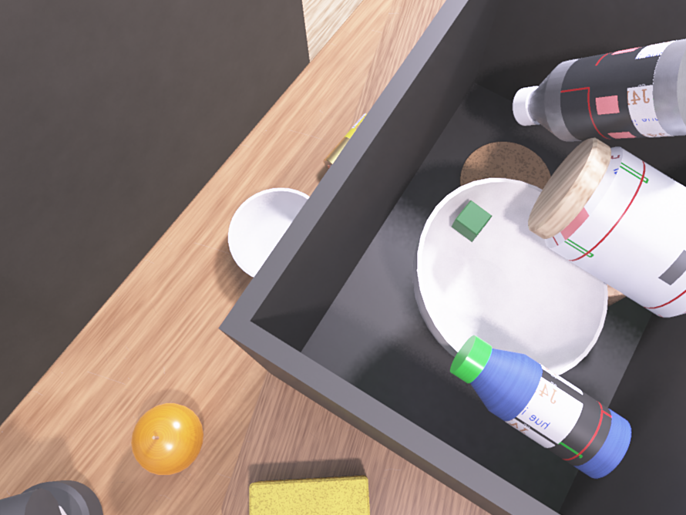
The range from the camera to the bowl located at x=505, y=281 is 51 cm.
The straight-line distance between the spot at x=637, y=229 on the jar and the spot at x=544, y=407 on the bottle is 13.4 cm.
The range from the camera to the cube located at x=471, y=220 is 46.3 cm.
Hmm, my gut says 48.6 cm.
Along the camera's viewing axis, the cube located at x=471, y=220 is 46.3 cm out.
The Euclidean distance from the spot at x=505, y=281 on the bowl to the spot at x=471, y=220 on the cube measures 7.9 cm.
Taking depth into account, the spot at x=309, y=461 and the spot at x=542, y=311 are 24.9 cm apart.
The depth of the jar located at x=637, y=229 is 38.7 cm.
